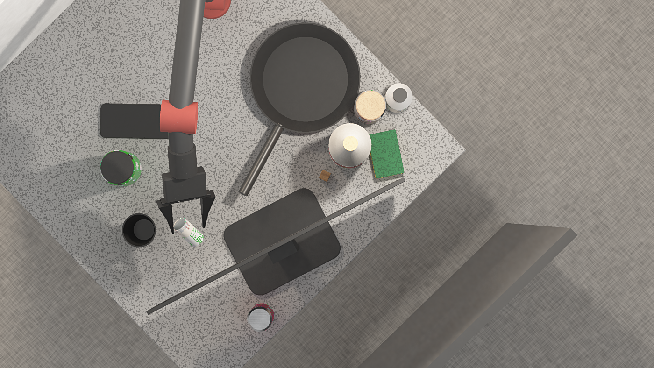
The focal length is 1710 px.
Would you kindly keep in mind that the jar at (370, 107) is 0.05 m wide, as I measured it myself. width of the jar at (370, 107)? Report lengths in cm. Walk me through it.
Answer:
Physical size ≈ 5.0 cm (your figure)
Answer: 5.0 cm
